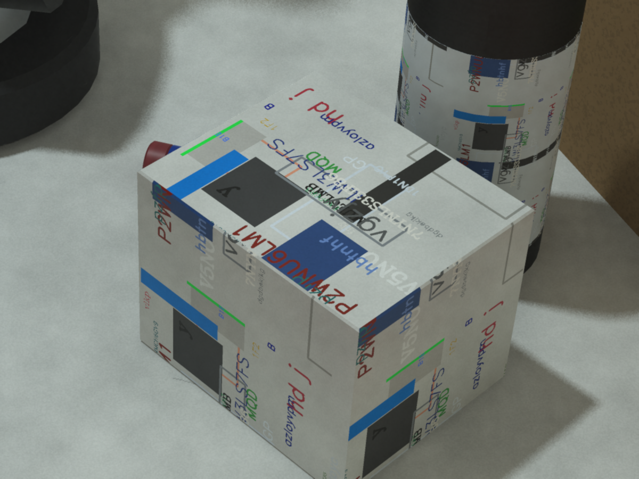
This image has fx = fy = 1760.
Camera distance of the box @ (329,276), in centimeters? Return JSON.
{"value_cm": 60.5}
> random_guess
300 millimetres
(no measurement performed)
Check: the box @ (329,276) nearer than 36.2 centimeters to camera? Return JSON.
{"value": false}
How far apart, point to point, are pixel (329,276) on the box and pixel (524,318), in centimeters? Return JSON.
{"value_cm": 14.4}
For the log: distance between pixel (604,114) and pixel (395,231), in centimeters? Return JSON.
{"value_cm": 17.6}
